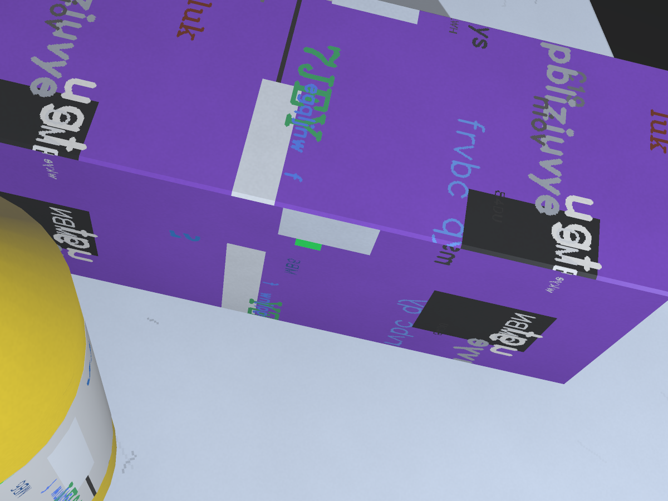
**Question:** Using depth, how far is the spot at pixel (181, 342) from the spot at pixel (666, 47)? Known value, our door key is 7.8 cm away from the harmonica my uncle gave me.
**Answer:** 155.5 cm

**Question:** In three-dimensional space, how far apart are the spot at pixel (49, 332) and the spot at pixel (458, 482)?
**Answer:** 14.1 cm

